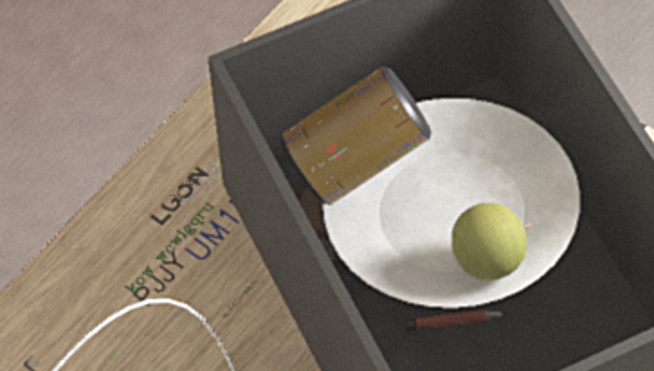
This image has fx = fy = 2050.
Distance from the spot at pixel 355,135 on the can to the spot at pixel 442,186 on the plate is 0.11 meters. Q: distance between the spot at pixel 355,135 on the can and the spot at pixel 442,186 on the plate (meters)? 0.11
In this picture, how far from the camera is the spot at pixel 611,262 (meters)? 1.69
